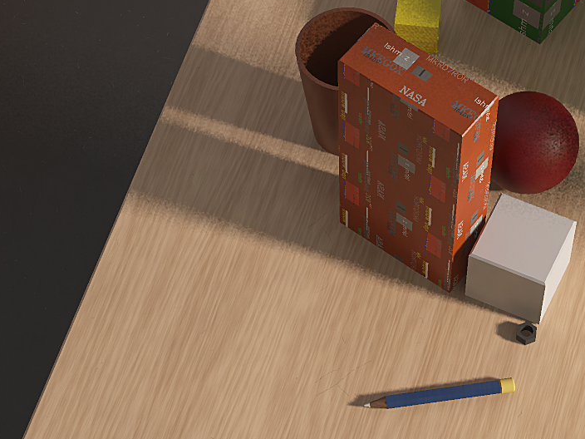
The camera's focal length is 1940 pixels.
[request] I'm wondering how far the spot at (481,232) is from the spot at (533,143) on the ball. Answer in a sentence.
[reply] Between the spot at (533,143) on the ball and the spot at (481,232), the distance is 0.073 metres.
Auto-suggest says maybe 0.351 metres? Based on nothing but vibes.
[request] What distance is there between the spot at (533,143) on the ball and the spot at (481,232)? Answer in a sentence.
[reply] As the crow flies, the spot at (533,143) on the ball to the spot at (481,232) is 0.073 metres.
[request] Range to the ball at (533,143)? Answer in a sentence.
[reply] Seen from the camera, the ball at (533,143) lies at a depth of 1.292 metres.
